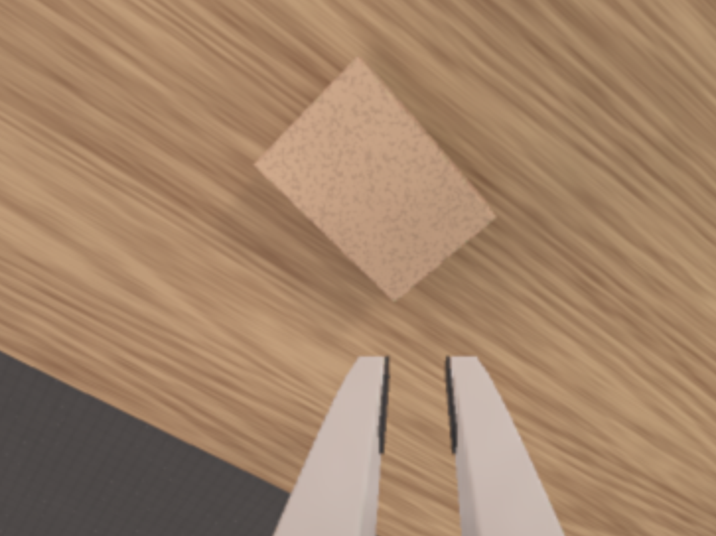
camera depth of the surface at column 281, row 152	151 mm
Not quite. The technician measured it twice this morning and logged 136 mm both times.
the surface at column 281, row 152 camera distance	136 mm
